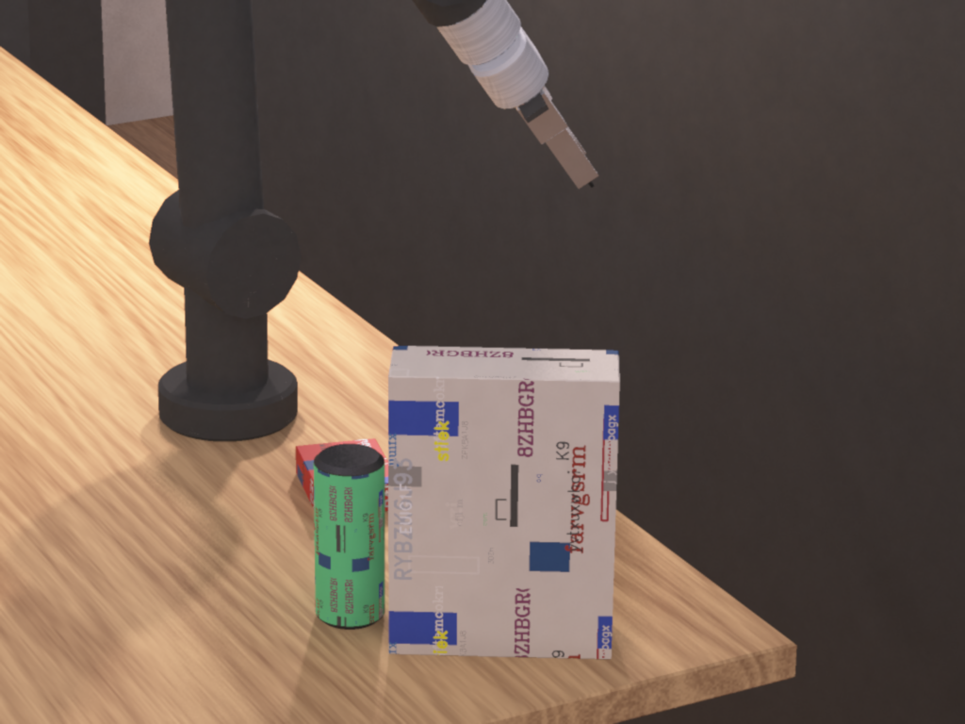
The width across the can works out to 0.05 m.
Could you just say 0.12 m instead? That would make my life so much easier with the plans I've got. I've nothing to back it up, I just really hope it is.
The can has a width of 0.05 m.
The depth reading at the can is 2.21 m.
